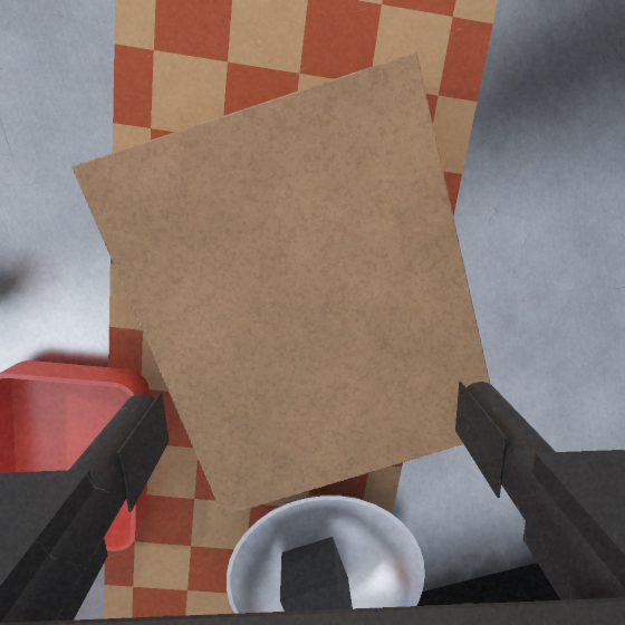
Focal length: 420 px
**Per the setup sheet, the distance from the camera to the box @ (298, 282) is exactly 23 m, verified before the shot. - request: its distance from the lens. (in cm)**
23 m can't be right. It looks like about 23.4 centimetres.

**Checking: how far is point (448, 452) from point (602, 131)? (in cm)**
About 24.9 centimetres

